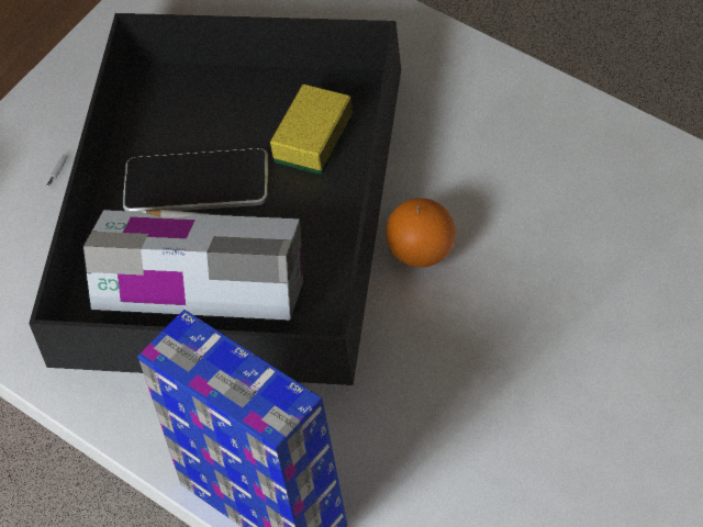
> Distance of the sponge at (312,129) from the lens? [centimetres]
~192 cm.
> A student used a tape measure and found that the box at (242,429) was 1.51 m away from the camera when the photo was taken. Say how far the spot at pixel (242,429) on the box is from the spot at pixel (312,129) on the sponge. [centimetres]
~49 cm.
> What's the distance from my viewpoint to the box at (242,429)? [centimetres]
151 cm.
